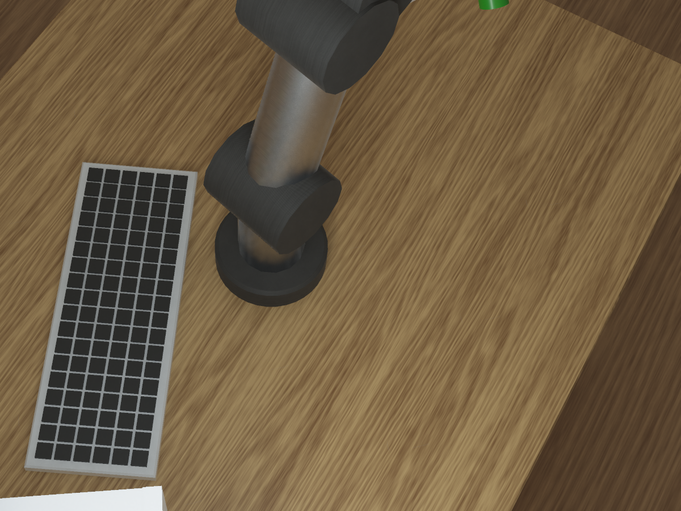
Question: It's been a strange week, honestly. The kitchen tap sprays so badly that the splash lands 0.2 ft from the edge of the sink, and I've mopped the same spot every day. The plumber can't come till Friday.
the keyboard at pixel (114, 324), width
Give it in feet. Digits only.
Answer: 0.4

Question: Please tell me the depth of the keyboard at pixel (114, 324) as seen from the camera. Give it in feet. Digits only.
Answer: 4.2

